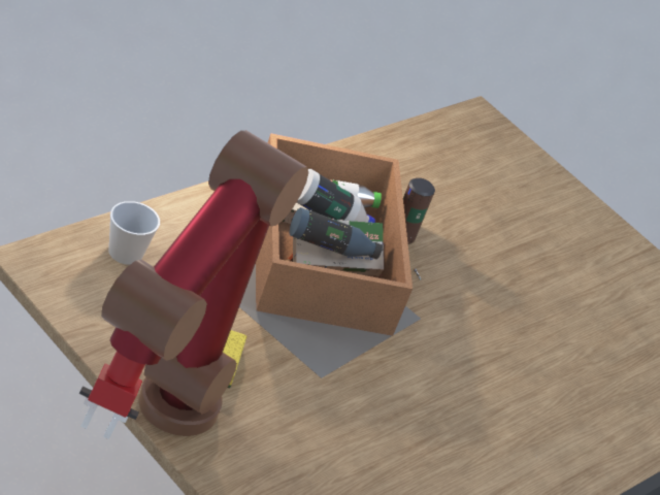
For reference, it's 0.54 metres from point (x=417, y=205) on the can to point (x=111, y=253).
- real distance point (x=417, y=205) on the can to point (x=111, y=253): 0.54 metres
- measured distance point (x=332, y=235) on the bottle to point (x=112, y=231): 0.35 metres
